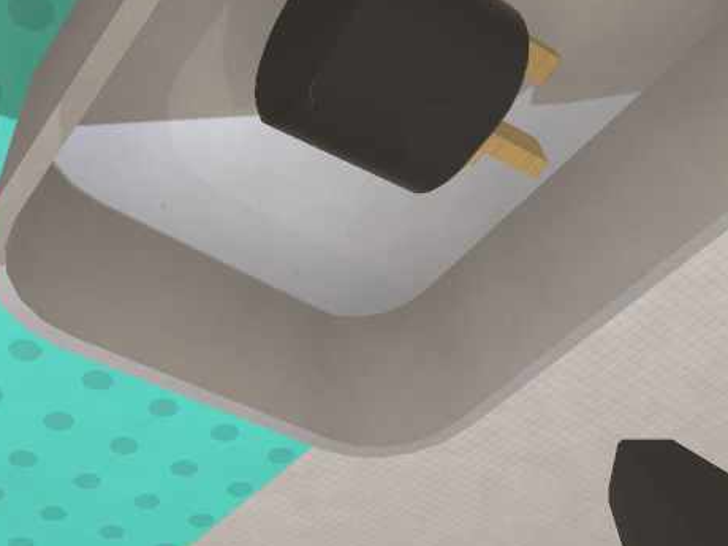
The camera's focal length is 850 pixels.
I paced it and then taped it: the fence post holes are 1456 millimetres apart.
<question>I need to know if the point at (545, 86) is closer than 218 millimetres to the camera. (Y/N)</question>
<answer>Y</answer>
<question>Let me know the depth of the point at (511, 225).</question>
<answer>200 millimetres</answer>
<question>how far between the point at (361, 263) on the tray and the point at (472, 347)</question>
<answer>34 millimetres</answer>
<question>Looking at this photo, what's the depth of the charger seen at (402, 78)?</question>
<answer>137 millimetres</answer>
